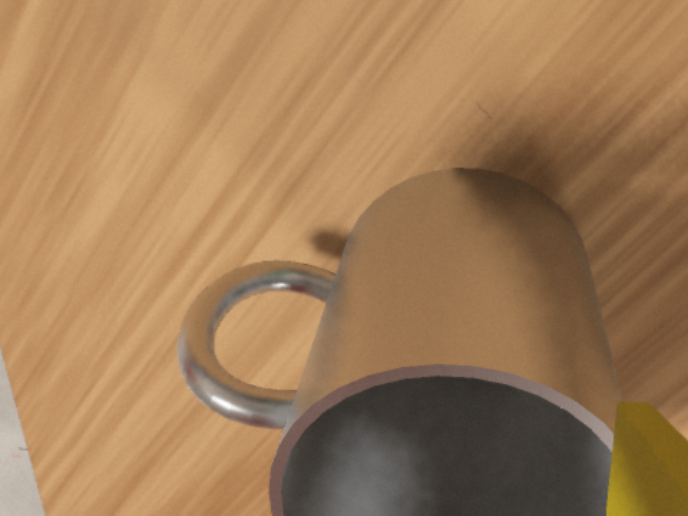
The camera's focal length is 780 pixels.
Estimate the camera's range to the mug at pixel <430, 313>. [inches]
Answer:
6.9 in.
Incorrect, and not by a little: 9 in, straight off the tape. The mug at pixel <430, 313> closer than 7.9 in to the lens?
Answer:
No.
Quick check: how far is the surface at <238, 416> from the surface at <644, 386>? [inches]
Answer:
8.2 in.
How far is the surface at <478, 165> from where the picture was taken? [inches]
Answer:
12.7 in.
